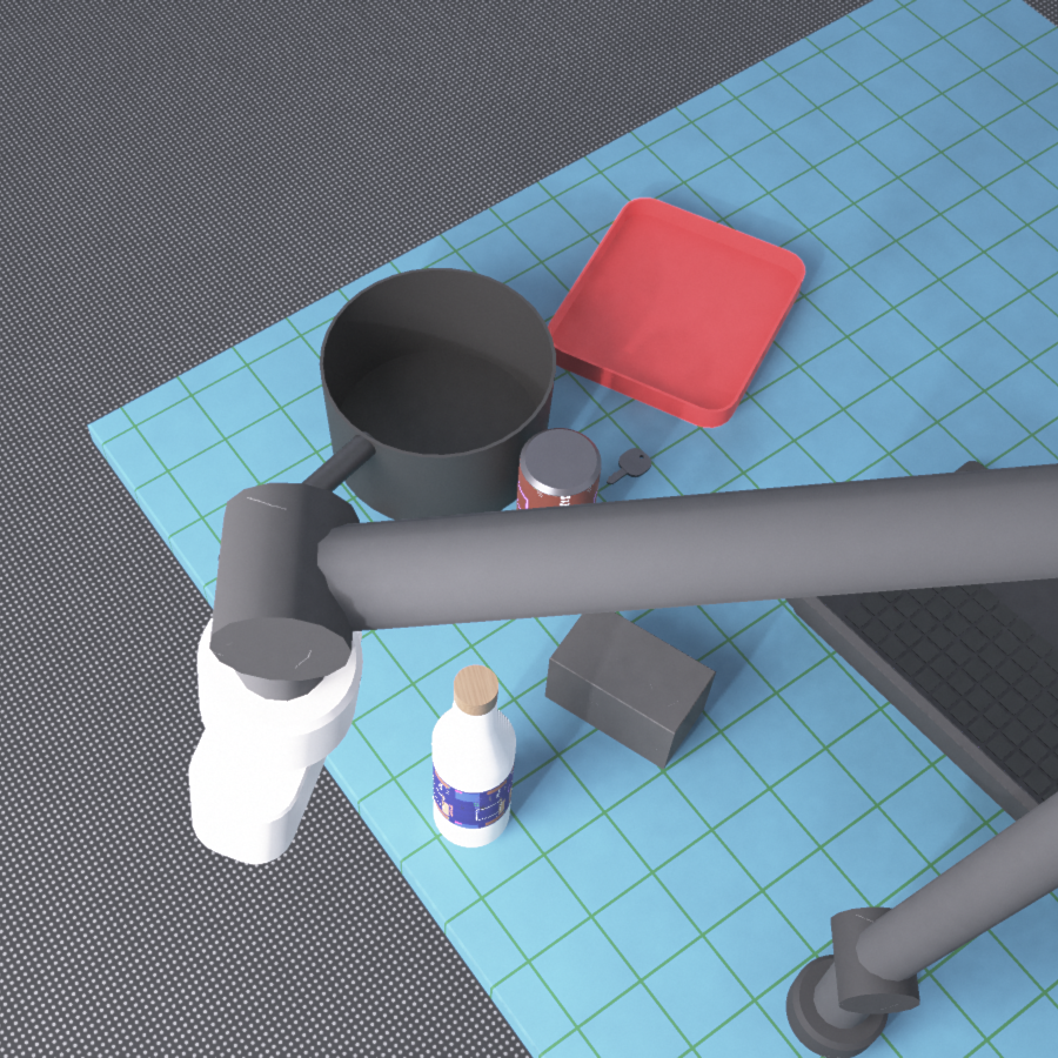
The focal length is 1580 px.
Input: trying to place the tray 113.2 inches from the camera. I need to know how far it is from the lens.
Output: 59.2 inches
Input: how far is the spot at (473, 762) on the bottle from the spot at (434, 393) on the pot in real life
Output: 17.8 inches
